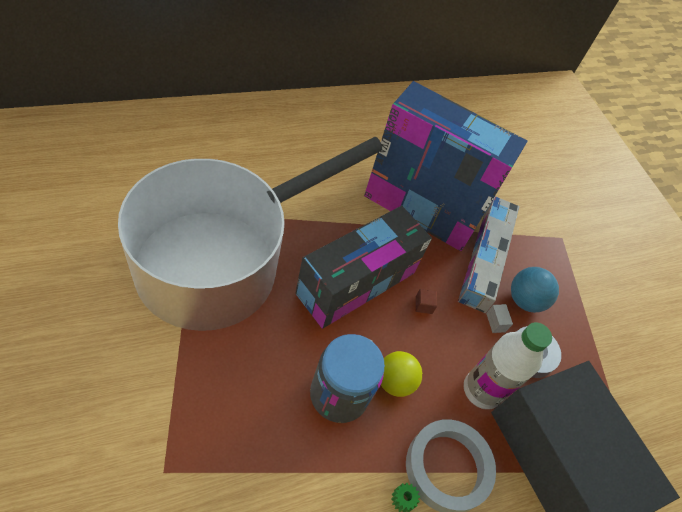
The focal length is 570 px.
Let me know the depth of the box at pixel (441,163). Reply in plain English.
It's 792 millimetres away.
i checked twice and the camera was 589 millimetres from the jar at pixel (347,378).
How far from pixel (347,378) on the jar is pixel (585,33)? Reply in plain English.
838 millimetres
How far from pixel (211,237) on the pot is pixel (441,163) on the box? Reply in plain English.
I get 319 millimetres.
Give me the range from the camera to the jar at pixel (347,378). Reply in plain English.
Depth: 589 millimetres.
